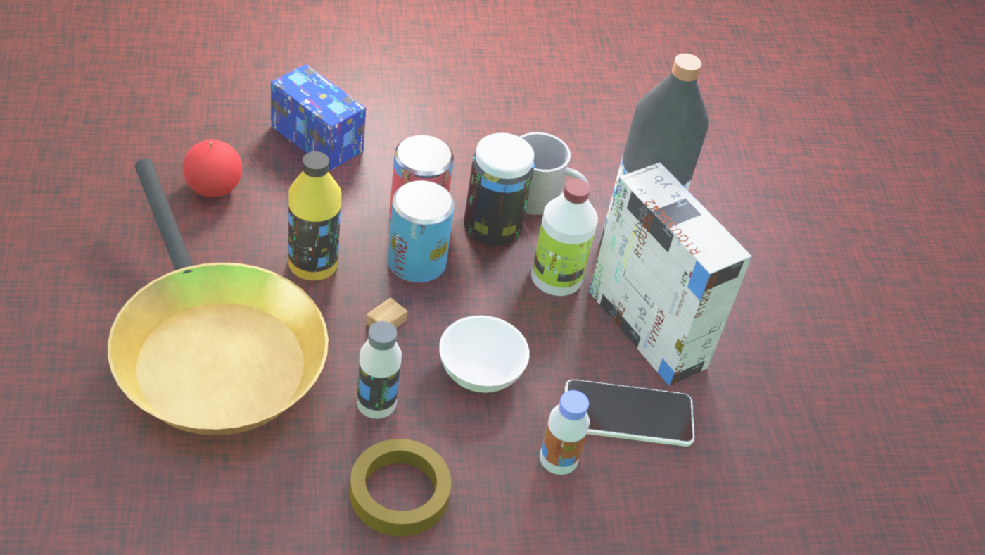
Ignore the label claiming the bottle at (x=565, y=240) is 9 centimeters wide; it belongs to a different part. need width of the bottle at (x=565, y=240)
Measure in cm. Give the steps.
Distance from the camera ≈ 150.6 cm
Edge pixels: (540, 230), (592, 243)
Span in pixels = √((592 - 540)² + (243 - 230)²) = 54 px
Focal length ≈ 1250 px
Real span = distance from the camera · span in pixels / focal length = 150.6 · 54 / 1250 = 6.5 cm
